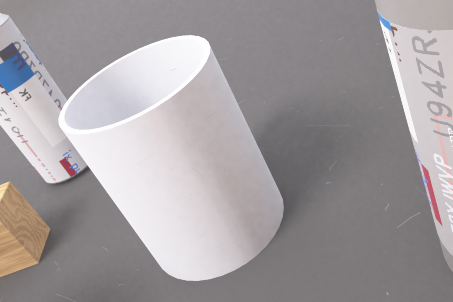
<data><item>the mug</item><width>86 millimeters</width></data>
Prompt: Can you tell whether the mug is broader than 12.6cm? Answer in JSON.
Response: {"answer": false}

